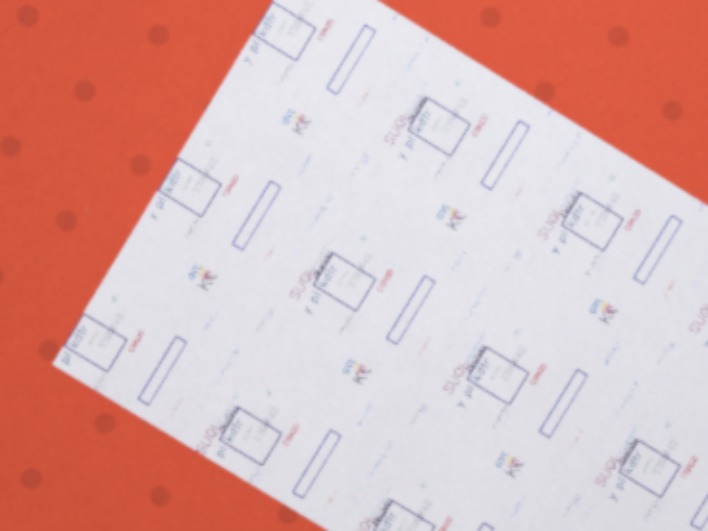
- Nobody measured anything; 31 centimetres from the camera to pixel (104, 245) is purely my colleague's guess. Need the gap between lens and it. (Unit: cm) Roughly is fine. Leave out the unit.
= 41
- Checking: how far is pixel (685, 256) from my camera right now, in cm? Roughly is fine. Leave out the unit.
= 44
